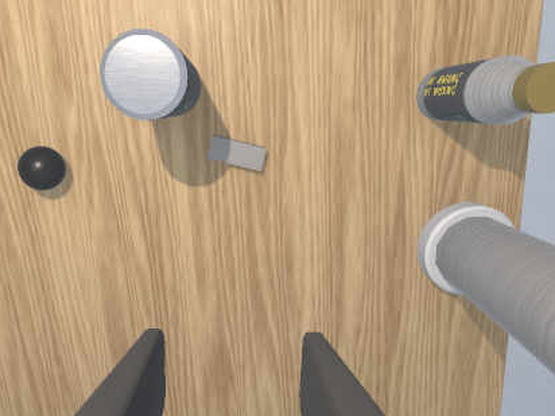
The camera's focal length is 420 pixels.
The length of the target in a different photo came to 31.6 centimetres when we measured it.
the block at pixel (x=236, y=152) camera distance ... 38.5 centimetres
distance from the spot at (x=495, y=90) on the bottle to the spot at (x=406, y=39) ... 12.1 centimetres
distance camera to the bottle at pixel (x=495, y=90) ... 29.9 centimetres
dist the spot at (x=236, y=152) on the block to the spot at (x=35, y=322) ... 27.2 centimetres
